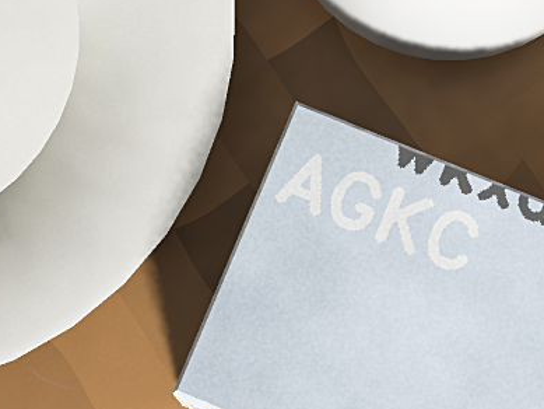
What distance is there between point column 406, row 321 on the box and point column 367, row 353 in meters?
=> roughly 0.011 m
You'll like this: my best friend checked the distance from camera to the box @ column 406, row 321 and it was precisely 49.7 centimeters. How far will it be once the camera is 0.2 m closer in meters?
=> 0.297 m
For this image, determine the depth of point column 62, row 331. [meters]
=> roughly 0.515 m
